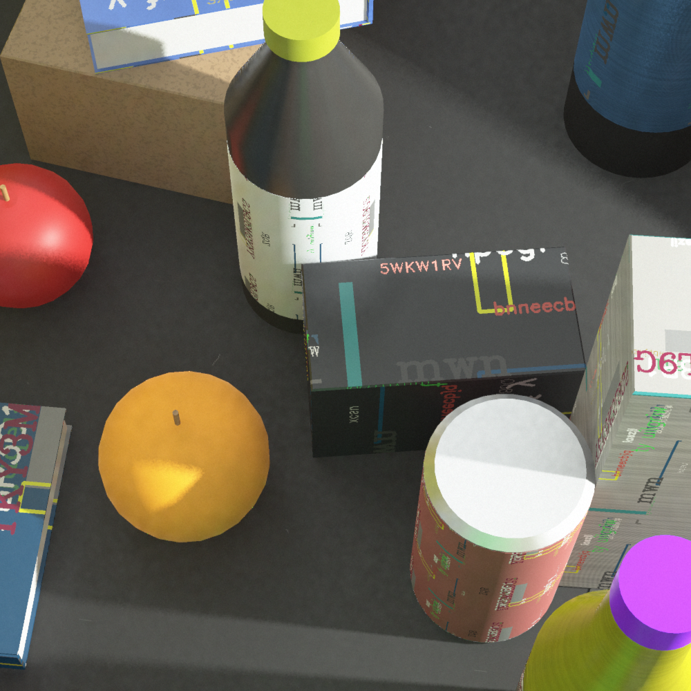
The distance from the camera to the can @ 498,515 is 57 cm.
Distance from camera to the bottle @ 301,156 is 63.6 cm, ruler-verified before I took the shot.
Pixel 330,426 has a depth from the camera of 70.5 cm.
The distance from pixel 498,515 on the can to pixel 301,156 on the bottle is 17.1 cm.
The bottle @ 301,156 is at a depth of 63.6 cm.
